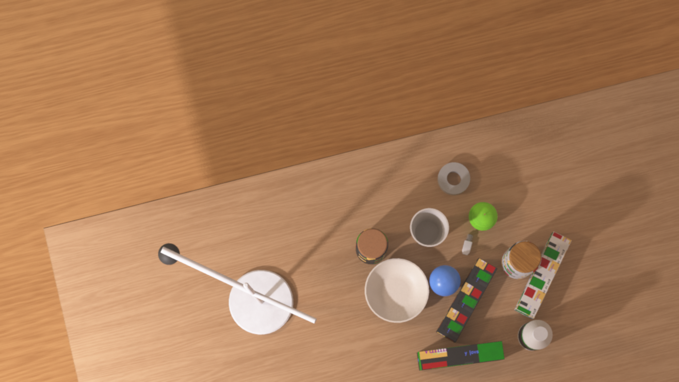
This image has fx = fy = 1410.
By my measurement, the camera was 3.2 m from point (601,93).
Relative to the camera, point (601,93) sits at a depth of 3.2 m.
